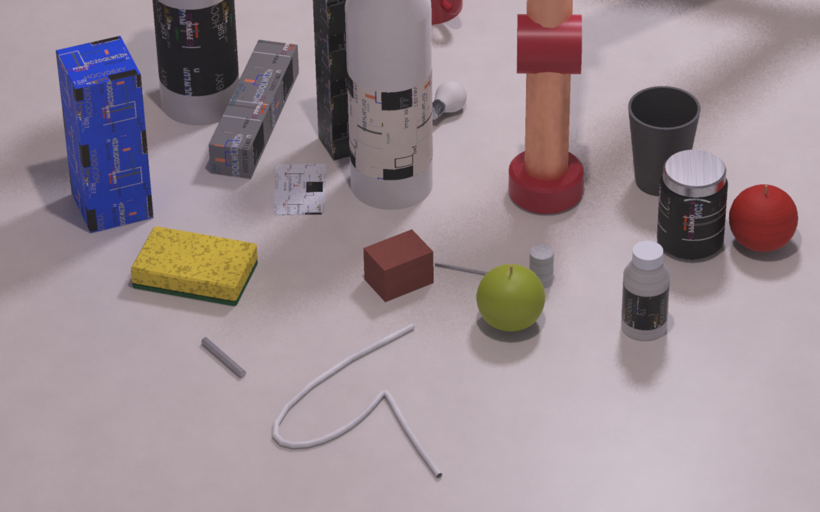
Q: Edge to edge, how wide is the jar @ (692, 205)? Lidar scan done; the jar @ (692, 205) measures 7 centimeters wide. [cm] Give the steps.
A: Real size: about 7.0 cm (from the question)
Answer: 7.0 cm
